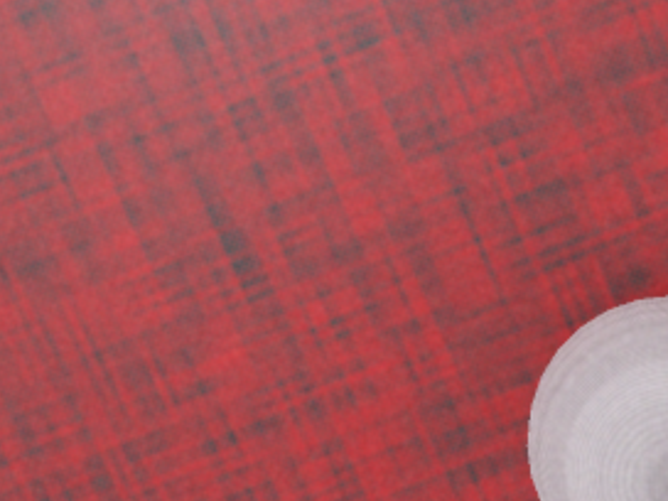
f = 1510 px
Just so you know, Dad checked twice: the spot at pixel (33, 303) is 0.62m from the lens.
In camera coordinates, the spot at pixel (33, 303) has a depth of 0.62m.
